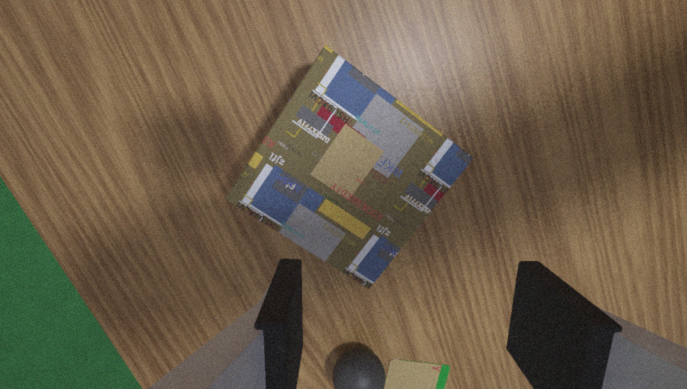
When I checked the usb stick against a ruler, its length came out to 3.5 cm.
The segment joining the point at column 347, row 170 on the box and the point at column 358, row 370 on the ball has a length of 16.5 cm.
